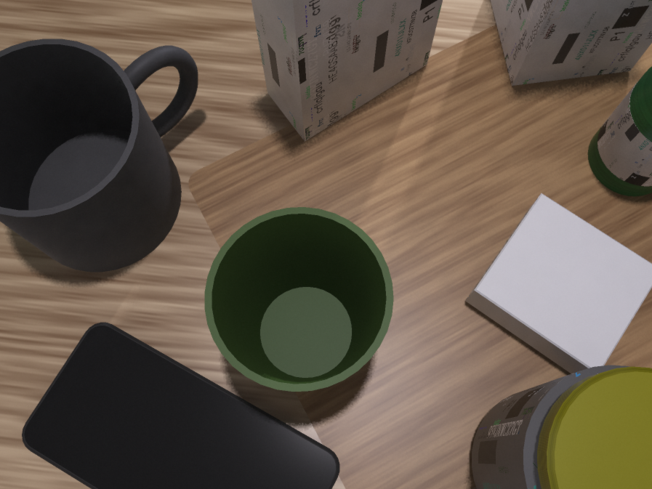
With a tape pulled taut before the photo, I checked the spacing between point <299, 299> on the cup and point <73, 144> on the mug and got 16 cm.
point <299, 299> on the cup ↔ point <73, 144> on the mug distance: 16 cm
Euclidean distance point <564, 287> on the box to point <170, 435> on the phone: 21 cm
